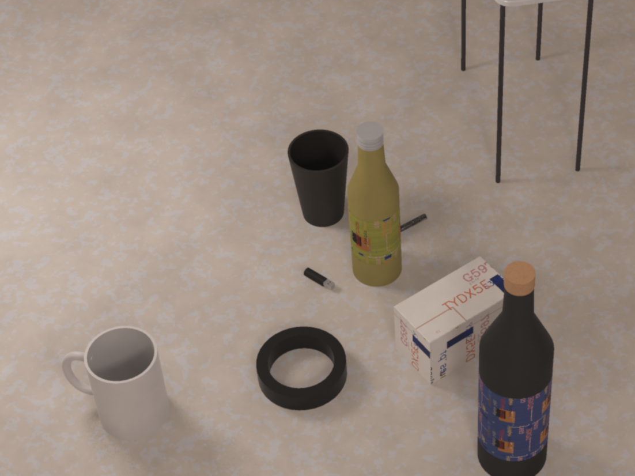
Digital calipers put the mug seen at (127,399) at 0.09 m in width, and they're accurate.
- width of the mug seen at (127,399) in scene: 0.09 m.
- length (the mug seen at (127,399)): 0.13 m.
